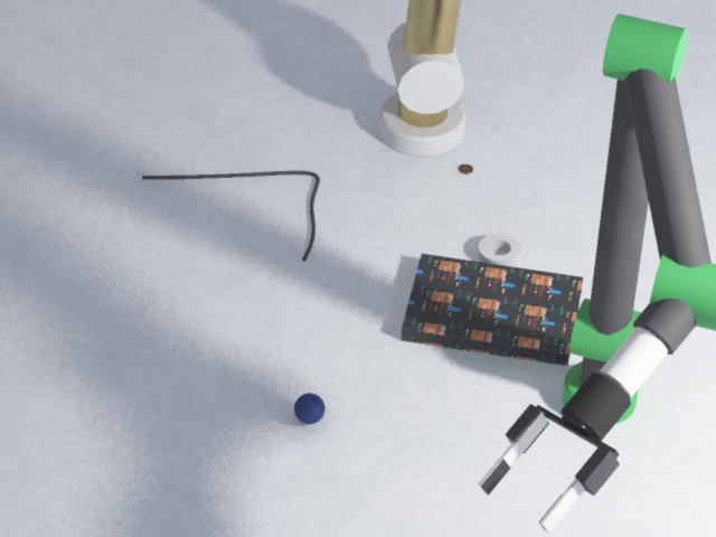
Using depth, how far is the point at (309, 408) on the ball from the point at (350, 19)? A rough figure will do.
About 88 cm, straight-line.
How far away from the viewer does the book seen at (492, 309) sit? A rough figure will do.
Maybe 316 cm.
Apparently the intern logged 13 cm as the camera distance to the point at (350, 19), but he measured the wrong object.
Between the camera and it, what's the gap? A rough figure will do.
About 367 cm from the camera.
